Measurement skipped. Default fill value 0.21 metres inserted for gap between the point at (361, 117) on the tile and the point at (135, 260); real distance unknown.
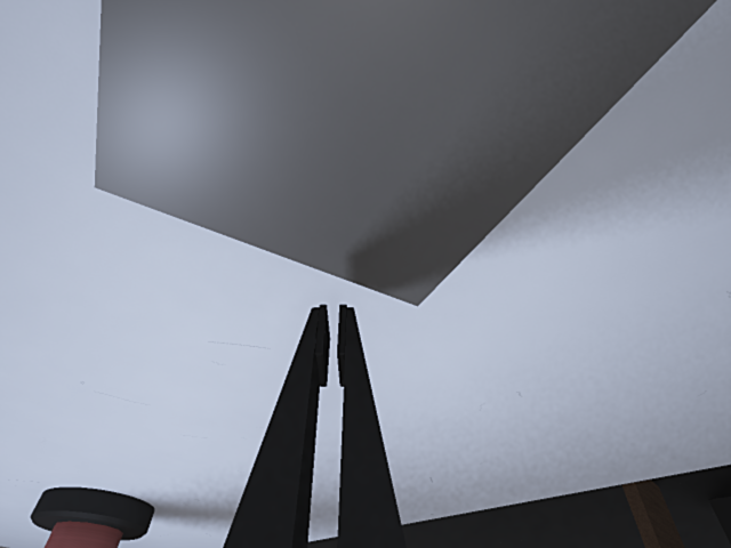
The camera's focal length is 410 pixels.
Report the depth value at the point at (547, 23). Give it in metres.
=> 0.08 metres
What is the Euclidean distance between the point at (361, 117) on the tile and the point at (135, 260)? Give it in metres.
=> 0.09 metres
